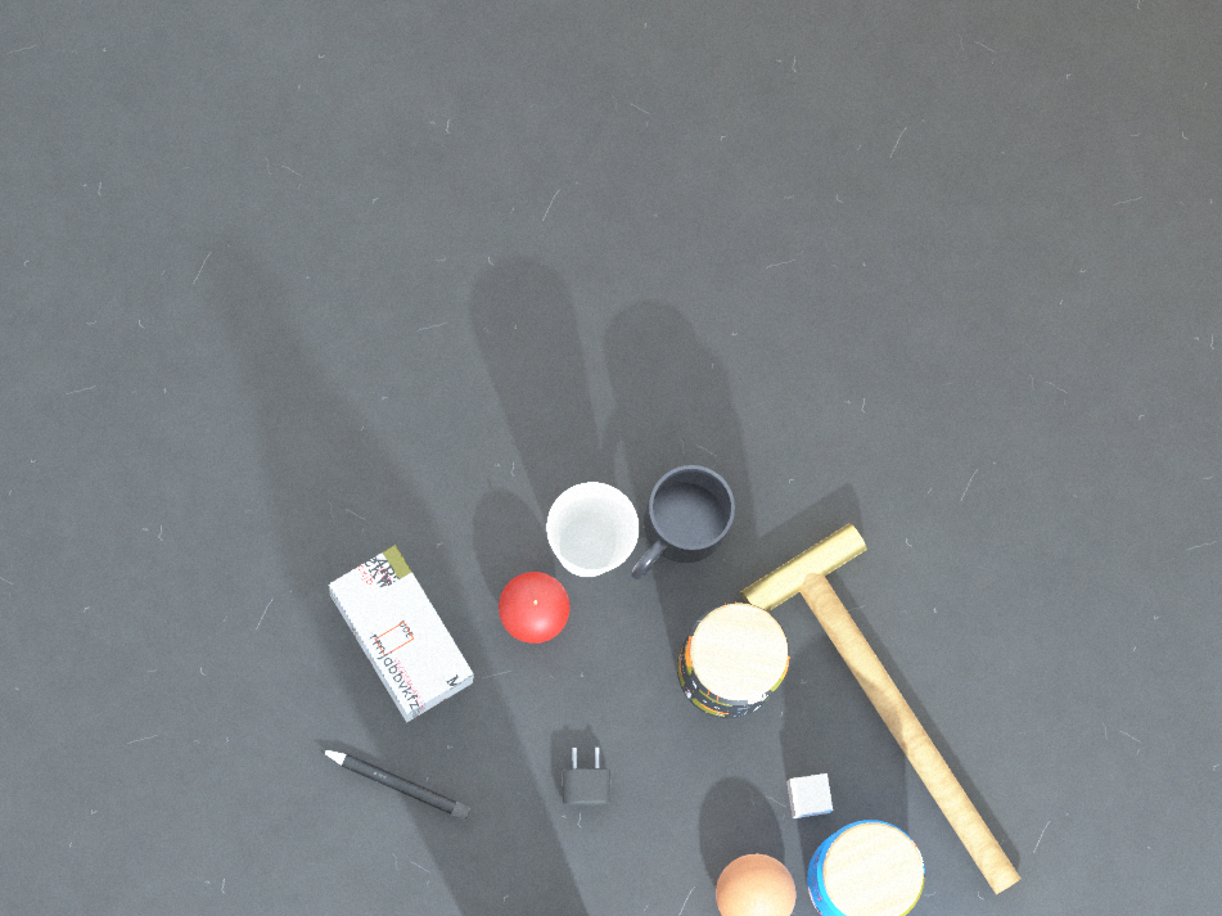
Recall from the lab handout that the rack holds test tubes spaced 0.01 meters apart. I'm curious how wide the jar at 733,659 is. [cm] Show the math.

Depth ≈ 327.5 cm
Opposite edges: (687, 637), (779, 683)
Apparent size = √((779 − 687)² + (683 − 637)²) = 103 px
Focal length ≈ 4010 px
Physical size = depth × apparent size / focal length = 327.5 × 103 / 4010 = 8.4 cm
